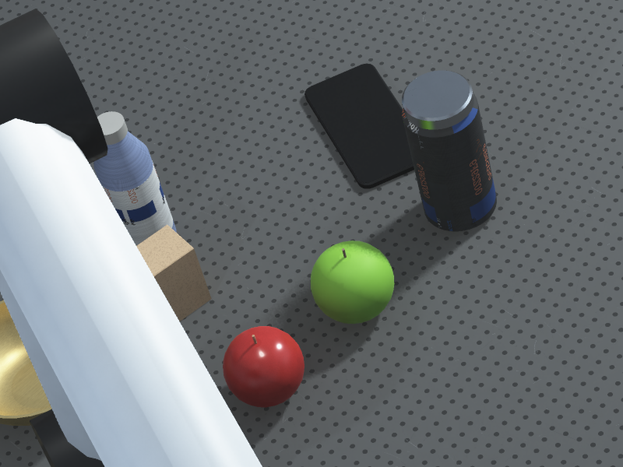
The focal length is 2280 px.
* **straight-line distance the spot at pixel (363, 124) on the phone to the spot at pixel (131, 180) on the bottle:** 26 cm
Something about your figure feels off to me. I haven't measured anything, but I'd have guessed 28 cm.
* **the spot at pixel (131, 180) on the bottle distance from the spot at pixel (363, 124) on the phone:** 26 cm
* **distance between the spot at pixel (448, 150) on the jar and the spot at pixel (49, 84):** 64 cm
